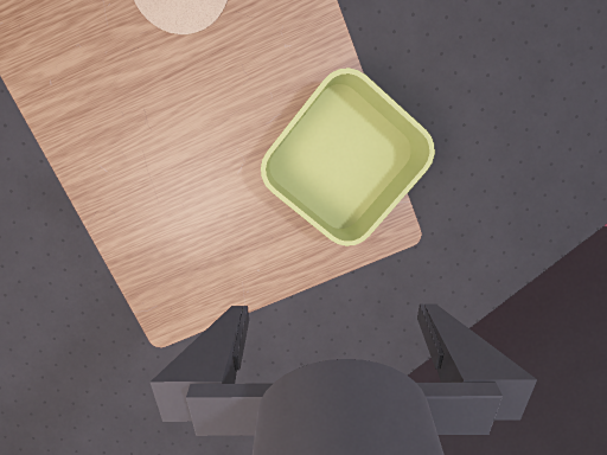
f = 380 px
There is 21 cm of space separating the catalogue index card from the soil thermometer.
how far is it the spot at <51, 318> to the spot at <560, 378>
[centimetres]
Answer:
About 75.1 cm.
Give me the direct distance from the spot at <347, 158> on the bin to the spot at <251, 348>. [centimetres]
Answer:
I'd say 26.9 cm.
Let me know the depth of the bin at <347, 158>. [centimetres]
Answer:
It's roughly 43.7 cm from the lens.
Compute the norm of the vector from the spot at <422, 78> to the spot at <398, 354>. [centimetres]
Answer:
Just about 34 cm.
